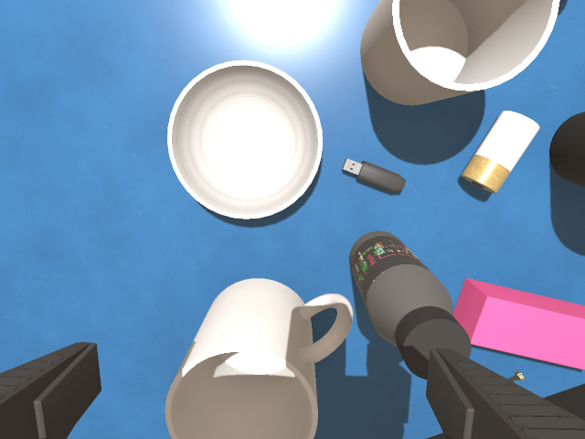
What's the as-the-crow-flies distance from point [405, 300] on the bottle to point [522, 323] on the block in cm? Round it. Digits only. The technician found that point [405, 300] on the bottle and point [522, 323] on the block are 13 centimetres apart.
13
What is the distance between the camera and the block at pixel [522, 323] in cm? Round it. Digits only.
26
